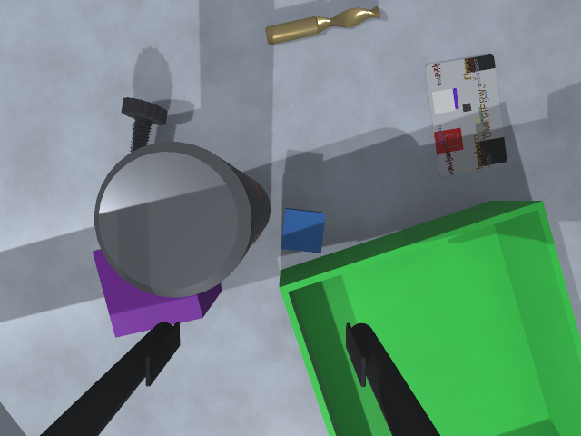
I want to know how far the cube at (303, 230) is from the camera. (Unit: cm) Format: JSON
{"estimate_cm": 20}

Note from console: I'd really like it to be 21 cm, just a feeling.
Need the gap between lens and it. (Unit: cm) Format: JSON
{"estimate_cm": 20}

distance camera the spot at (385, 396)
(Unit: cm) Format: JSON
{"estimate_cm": 8}

